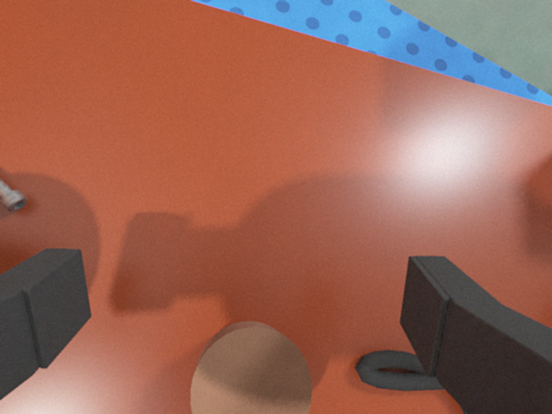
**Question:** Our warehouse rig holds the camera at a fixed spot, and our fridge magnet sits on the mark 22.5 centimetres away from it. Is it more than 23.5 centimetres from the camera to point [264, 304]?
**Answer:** no

